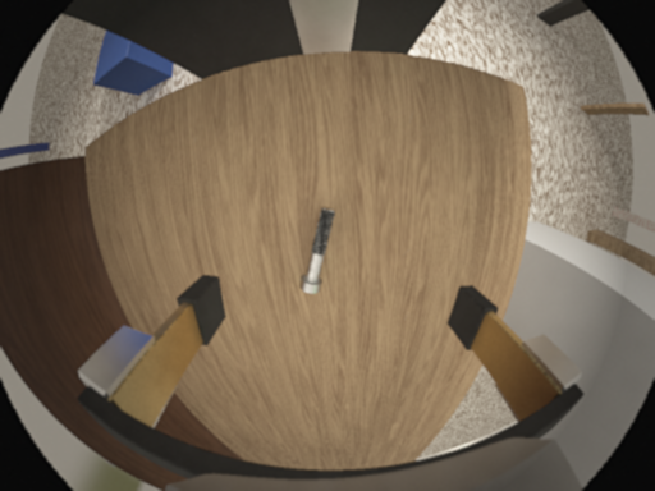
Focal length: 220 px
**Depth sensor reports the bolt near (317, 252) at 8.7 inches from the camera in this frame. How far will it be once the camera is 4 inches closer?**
Going by the figure you gave, it's 4.7 inches.

